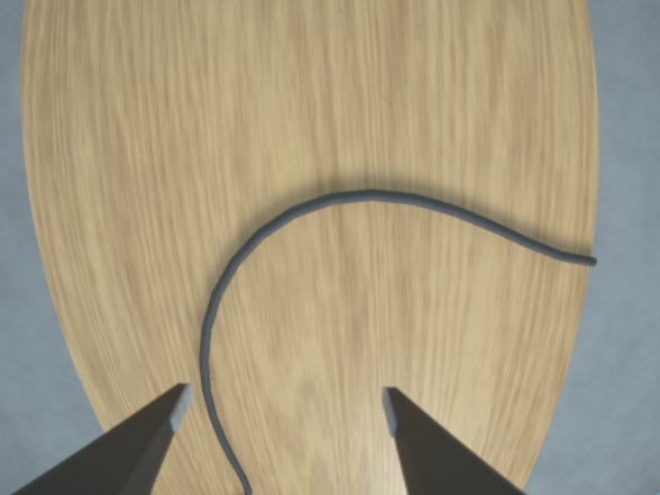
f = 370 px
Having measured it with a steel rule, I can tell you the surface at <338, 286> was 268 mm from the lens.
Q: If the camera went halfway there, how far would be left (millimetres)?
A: 134 mm
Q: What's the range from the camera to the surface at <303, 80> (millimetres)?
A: 228 mm
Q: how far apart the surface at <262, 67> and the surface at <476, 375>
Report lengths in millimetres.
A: 302 mm
